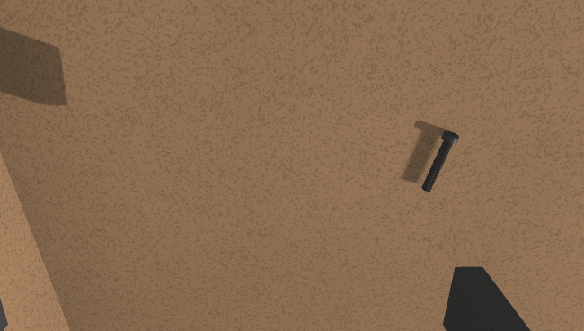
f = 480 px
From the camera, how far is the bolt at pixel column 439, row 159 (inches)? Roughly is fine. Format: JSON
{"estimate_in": 6}
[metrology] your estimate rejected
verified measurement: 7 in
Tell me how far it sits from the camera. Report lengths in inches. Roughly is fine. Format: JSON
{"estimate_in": 7}
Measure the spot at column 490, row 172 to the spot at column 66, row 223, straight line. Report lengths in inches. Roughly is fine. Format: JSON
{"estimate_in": 7}
